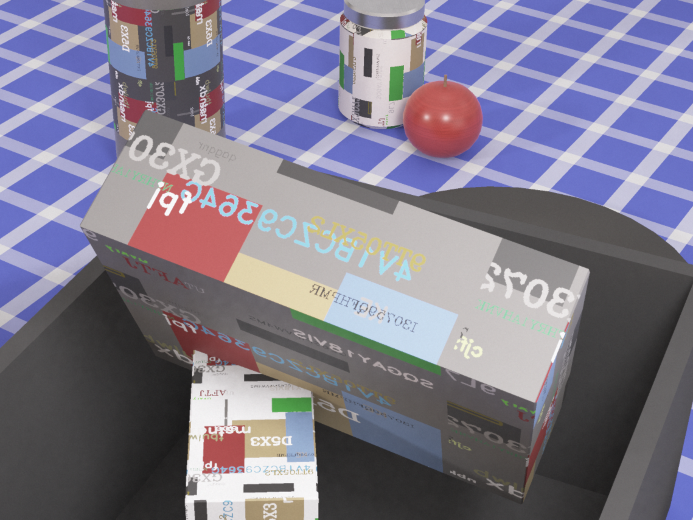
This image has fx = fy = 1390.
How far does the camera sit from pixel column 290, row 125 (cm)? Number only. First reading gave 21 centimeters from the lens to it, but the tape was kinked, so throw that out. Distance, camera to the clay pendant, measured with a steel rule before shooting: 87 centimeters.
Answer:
118
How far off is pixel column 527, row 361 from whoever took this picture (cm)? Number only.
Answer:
54
